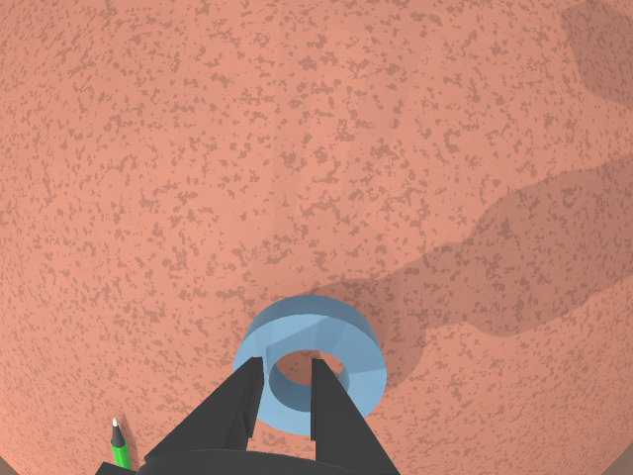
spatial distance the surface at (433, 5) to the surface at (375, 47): 0.04 m.
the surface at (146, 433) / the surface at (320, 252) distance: 0.16 m.
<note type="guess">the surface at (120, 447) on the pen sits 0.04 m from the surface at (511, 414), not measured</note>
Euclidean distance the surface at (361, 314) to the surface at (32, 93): 0.21 m.
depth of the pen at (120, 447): 0.14 m.
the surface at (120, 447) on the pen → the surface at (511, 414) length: 0.24 m.
